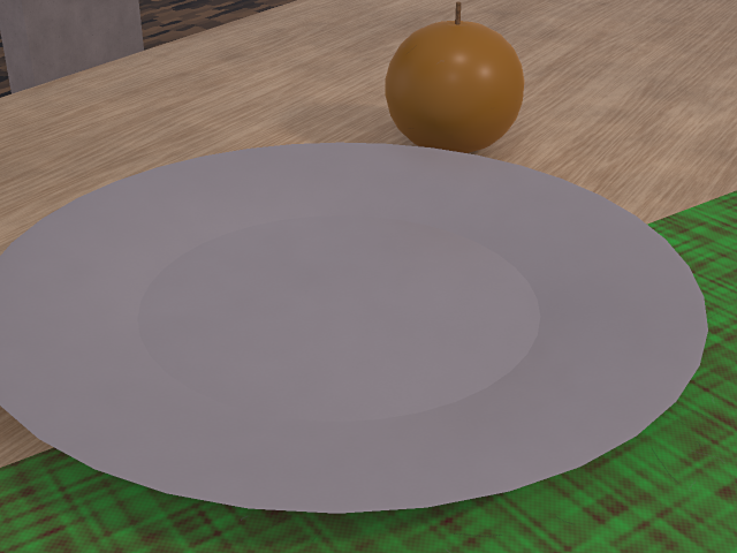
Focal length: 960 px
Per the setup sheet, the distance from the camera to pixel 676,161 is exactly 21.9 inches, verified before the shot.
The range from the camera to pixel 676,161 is 21.9 inches.
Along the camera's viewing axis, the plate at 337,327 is 15.1 inches out.
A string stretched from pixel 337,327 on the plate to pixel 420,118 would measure 7.3 inches.
